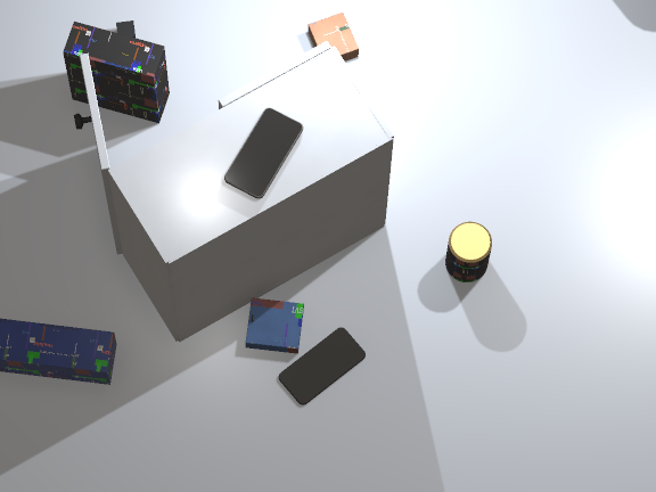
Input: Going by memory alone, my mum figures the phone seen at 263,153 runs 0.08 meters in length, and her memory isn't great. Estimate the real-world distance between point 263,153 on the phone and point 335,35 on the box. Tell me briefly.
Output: approx 0.54 meters
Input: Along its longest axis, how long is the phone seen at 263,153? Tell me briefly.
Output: About 0.15 meters.
